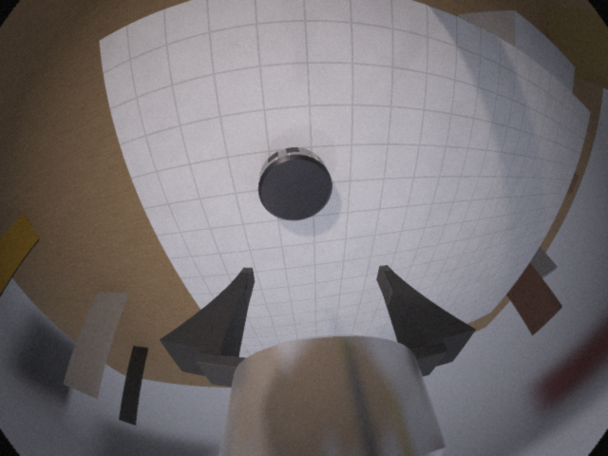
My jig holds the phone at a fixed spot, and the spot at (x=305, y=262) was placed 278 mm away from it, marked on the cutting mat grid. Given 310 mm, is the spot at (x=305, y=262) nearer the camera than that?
Yep.

